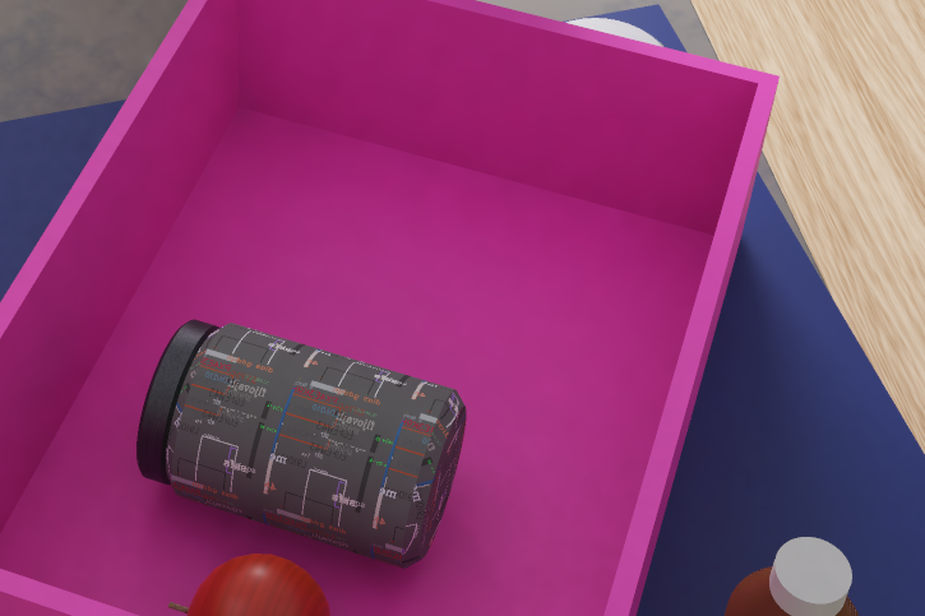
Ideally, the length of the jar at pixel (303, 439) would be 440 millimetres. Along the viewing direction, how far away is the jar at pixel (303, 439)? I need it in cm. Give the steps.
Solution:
True span ≈ 14.5 cm
Edges: (147, 392), (450, 485)
Apparent span = √((450 - 147)² + (485 - 392)²) = 317 px
Focal length ≈ 1990 px
Depth = focal length · true span / apparent span = 1990 · 14.5 / 317 = 91.0 cm
